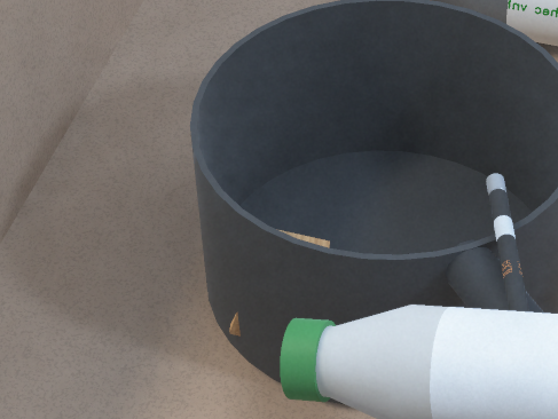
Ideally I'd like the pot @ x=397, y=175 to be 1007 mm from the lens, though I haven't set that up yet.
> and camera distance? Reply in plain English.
It's 970 mm away.
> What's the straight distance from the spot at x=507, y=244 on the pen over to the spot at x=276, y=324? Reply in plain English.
Looks like 115 mm.
